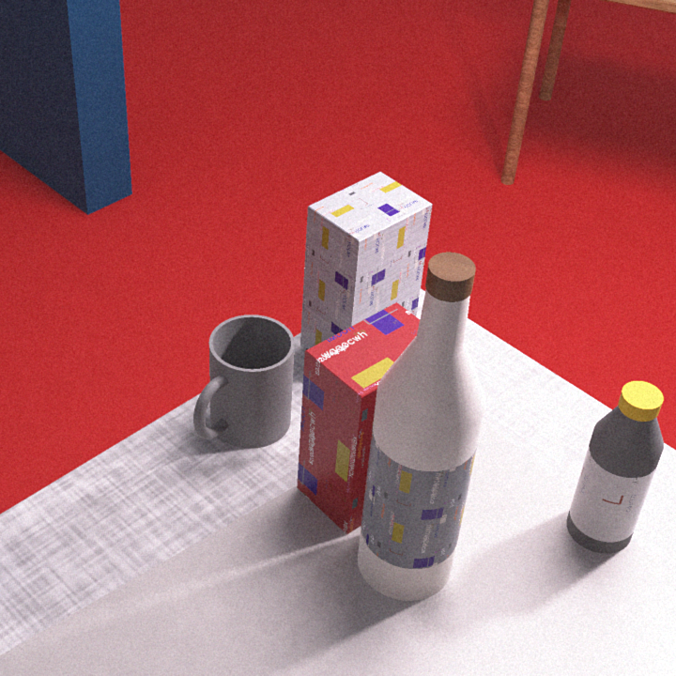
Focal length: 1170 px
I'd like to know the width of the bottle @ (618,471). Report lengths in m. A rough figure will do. 0.05 m
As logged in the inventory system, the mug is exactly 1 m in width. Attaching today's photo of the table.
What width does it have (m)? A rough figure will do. It looks closer to 0.07 m, so I'd double-check that 1 m.
